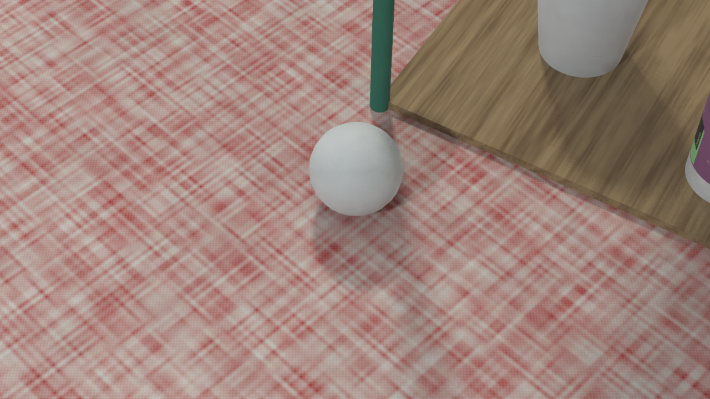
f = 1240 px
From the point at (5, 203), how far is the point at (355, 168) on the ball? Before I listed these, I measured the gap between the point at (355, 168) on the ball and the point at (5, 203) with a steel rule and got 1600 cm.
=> 1600 cm can't be right. It looks like about 22.1 cm.
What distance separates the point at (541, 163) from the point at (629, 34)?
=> 10.7 cm
